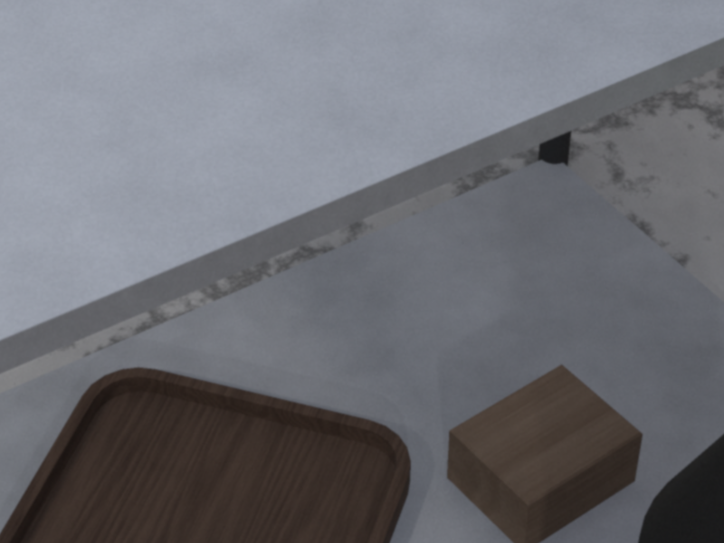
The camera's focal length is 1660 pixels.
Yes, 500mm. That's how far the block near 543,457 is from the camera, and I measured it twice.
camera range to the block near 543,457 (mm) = 500
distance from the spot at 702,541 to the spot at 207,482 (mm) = 238
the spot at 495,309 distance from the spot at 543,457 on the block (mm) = 91
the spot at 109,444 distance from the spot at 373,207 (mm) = 294
